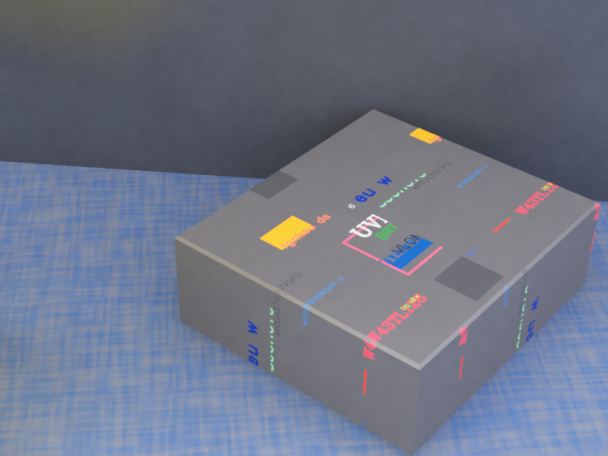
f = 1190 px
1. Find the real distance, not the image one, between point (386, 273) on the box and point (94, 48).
Around 12.4 cm
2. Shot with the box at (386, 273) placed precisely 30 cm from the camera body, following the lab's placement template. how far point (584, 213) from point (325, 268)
Around 7.5 cm
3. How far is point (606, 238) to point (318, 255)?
Around 10.5 cm
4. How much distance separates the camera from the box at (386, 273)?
30 cm
